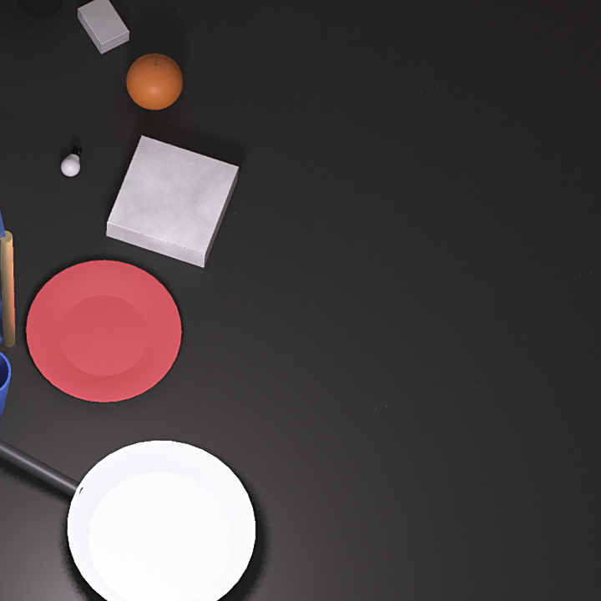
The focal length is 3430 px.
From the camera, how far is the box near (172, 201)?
4.58 metres

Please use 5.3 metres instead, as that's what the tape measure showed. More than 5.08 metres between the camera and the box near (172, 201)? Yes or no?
Yes

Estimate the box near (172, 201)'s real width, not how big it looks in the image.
0.16 metres

